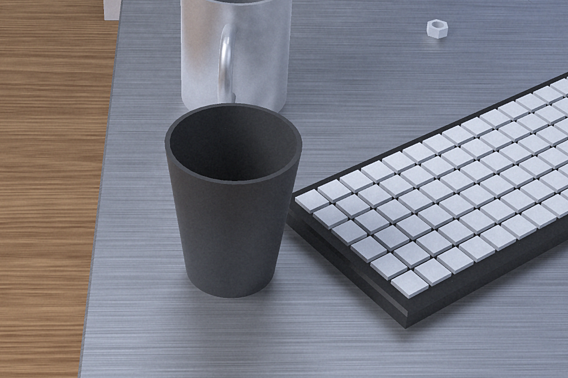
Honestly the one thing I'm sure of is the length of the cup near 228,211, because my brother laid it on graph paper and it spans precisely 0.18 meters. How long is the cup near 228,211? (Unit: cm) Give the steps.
Physical span ≈ 18.0 cm, as given
There's nothing to calculate: the length is 18.0 cm.
